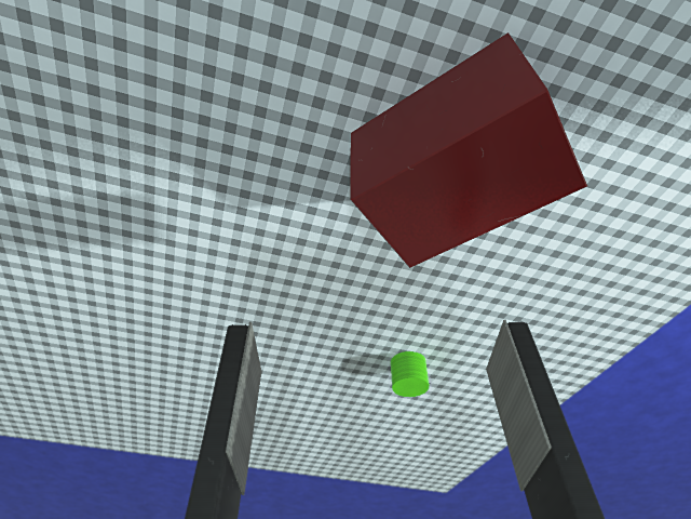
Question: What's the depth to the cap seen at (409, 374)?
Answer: around 9.4 inches

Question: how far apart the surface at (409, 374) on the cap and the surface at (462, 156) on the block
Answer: around 5.8 inches

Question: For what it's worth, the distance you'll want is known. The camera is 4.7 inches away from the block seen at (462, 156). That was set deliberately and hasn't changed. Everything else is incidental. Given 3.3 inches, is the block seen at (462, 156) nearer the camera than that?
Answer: no

